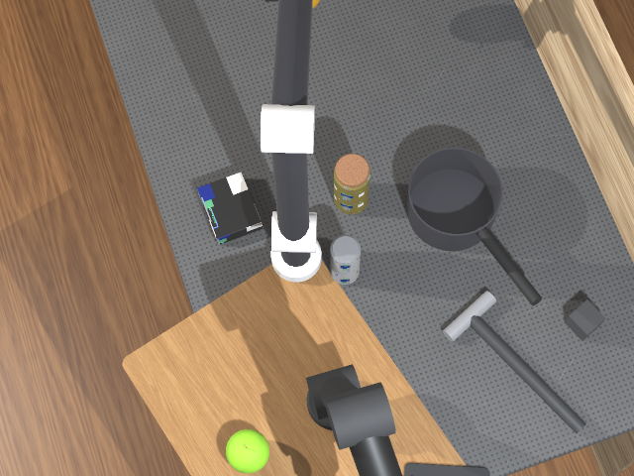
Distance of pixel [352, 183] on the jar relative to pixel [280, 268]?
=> 21 cm
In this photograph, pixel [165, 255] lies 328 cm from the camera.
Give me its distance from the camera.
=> 328 cm
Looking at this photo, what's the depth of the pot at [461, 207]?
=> 239 cm
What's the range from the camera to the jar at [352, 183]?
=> 226 cm
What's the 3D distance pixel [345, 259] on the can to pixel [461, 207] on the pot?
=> 29 cm
